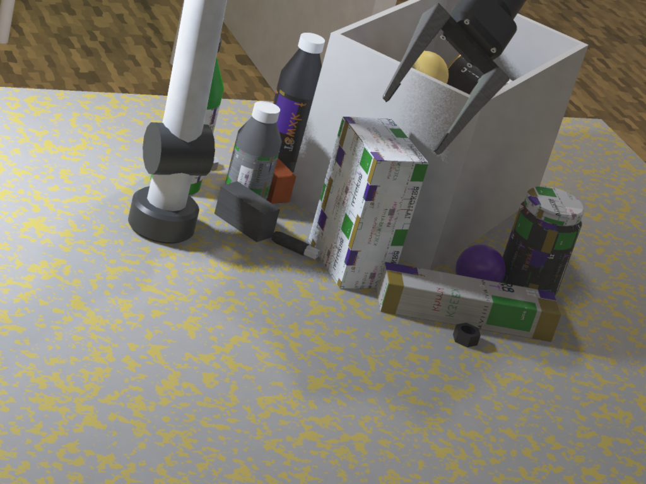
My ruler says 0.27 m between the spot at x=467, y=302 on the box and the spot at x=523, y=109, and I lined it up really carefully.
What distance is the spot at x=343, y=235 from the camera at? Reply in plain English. Depth: 1.93 m.
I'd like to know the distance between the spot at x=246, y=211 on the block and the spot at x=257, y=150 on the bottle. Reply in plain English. It comes to 0.07 m.
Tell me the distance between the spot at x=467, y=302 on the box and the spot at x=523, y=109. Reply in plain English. Using the given value, 0.27 m.
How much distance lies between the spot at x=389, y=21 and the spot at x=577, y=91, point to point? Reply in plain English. 2.23 m
